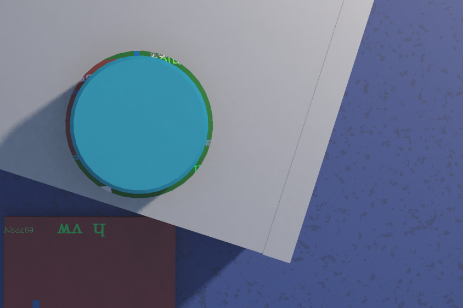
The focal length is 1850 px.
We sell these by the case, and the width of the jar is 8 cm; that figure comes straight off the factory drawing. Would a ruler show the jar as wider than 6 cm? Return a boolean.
true
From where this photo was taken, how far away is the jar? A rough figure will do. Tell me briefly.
The jar is at a depth of 99 cm.
